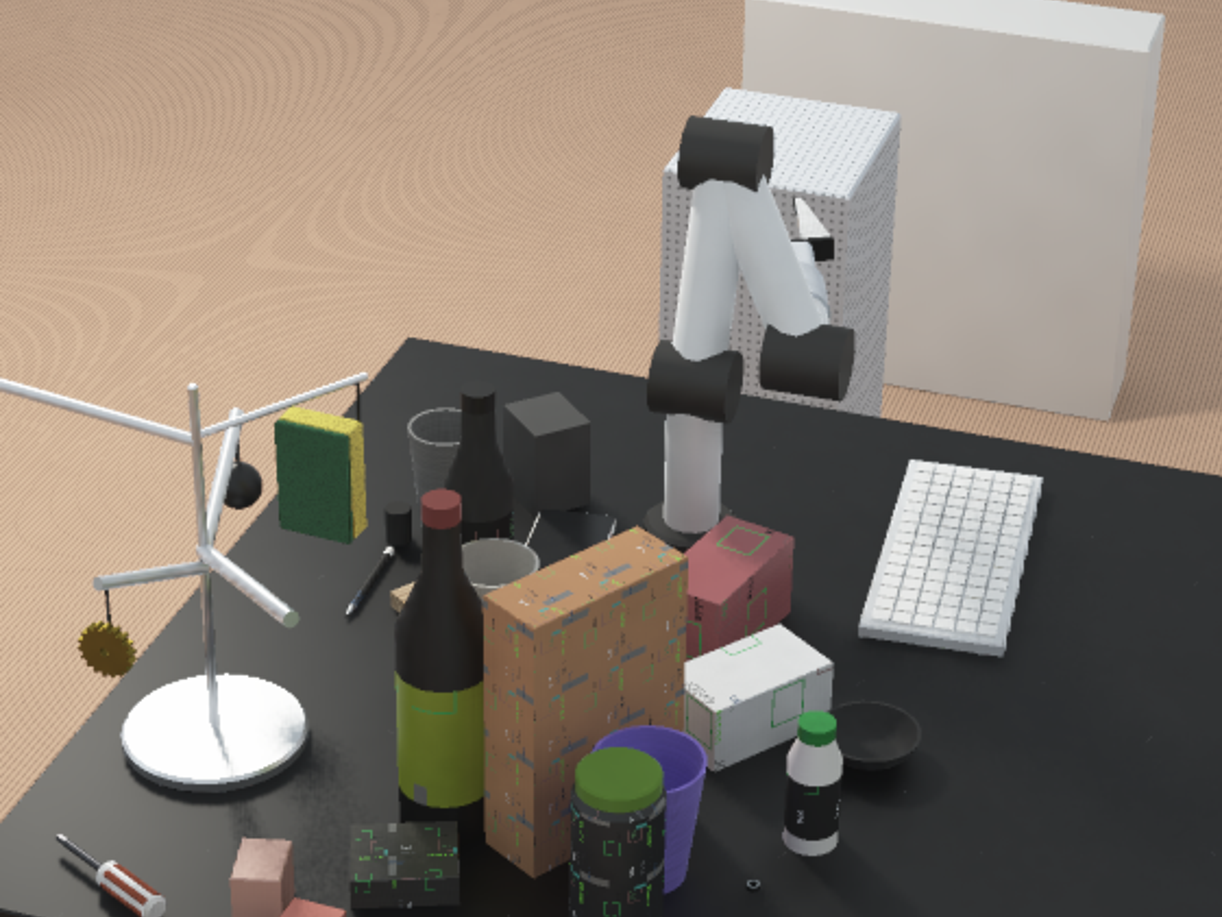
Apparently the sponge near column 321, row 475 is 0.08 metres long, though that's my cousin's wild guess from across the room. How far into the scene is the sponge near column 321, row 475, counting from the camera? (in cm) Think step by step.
True size ~ 10.5 cm
Edge pixels: (320, 412), (320, 536)
Apparent size = 536 - 412 = 124 px
Focal length ~ 2930 px
Depth = focal length * true size / apparent size = 2930 * 10.5 / 124 = 248.1 cm
